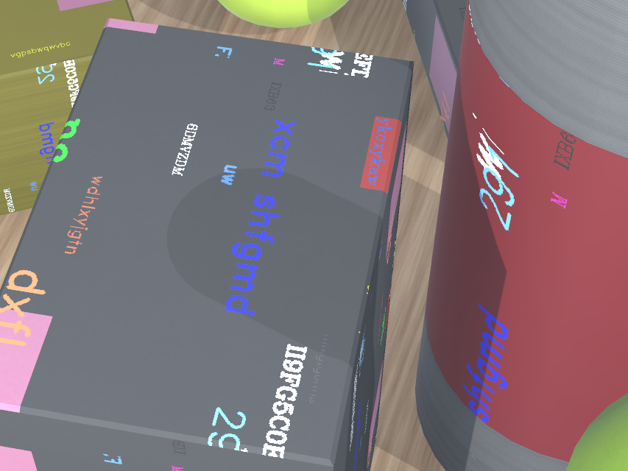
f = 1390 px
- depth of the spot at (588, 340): 12.2 inches.
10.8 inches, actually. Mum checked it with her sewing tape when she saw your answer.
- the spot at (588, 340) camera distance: 10.8 inches.
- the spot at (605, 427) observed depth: 8.2 inches.
